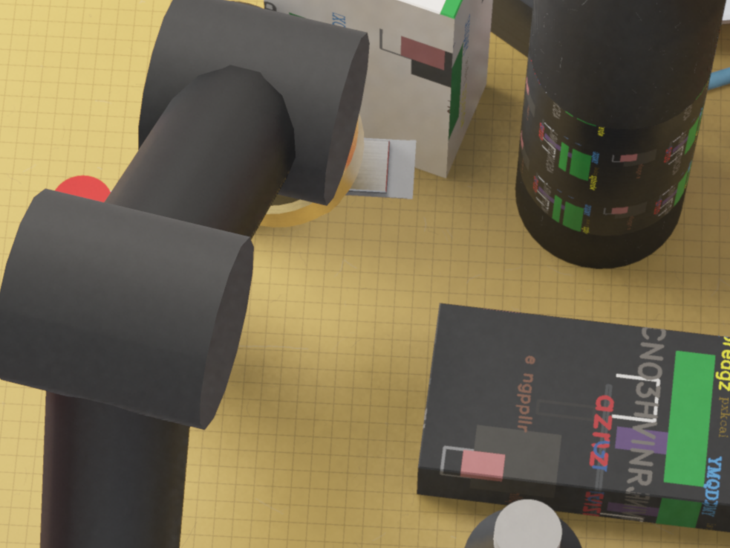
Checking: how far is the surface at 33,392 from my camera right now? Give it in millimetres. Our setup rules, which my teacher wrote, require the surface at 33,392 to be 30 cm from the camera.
1550 mm.
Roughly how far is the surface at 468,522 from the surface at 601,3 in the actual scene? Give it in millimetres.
297 mm.
